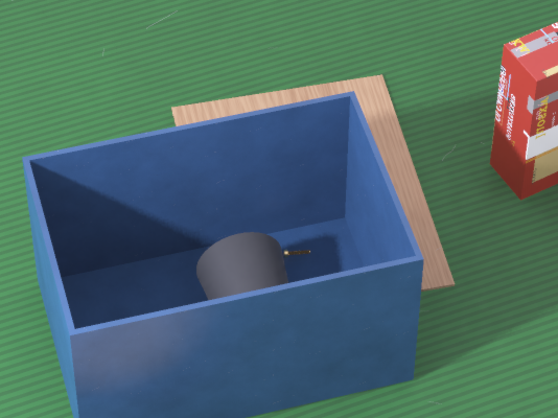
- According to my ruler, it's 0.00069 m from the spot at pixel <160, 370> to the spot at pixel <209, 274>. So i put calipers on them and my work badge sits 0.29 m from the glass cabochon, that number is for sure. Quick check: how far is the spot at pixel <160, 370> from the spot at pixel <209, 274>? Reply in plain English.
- 0.00069 m can't be right. It looks like about 0.14 m.
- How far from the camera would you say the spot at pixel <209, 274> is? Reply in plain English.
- Roughly 1.92 m.
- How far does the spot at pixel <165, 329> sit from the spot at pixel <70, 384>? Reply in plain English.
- 0.13 m or so.
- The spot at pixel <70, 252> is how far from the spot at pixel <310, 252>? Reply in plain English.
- They're about 0.22 m apart.
